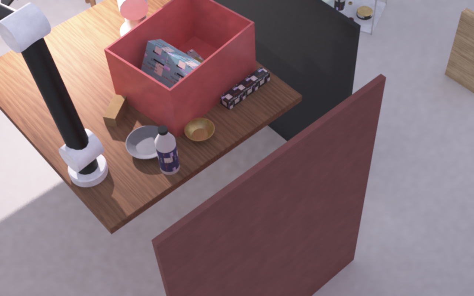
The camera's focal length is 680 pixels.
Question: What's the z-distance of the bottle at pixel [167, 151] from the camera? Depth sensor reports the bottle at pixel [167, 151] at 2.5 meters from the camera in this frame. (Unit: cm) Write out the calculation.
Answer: Distance from the camera: about 250.0 cm (from the question)
No estimate is needed, so the answer is 250.0 cm.
